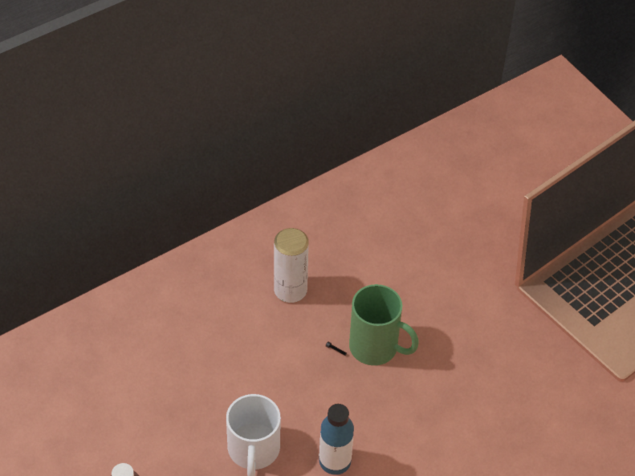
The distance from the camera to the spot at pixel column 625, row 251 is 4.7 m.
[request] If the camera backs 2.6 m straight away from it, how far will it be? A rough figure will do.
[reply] 7.3 m
